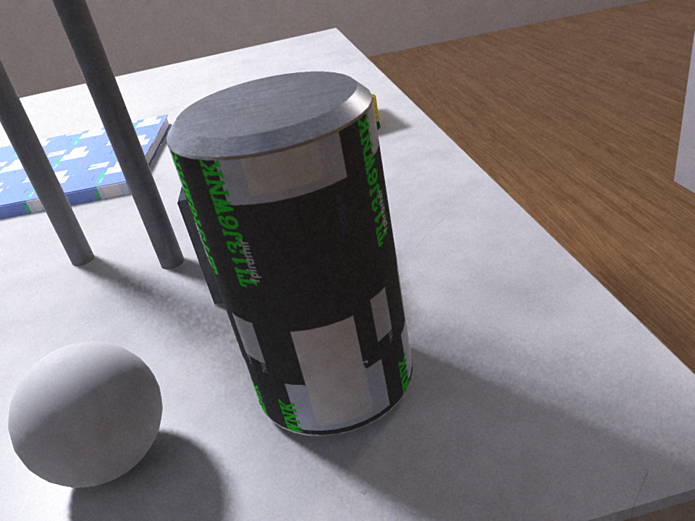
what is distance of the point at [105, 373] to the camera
roughly 20.5 centimeters

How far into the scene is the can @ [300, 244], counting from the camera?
roughly 17.6 centimeters

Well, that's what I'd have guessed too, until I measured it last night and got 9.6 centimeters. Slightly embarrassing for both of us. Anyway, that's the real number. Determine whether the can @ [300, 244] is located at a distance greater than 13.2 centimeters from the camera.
no

